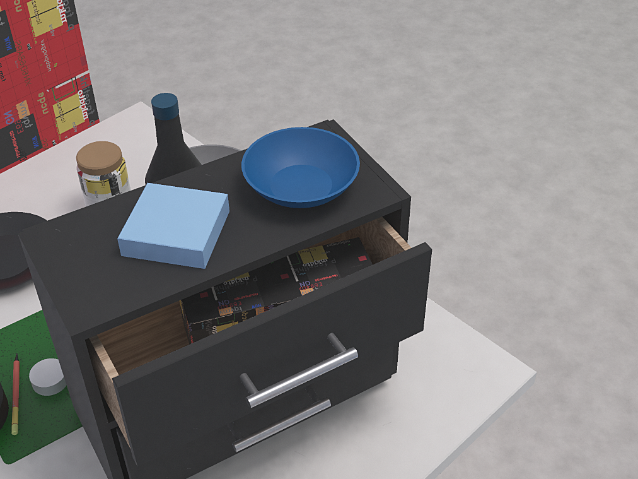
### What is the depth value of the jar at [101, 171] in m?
1.27 metres

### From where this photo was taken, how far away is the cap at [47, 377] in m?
1.128 metres

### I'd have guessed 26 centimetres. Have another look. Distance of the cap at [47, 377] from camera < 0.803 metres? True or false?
false

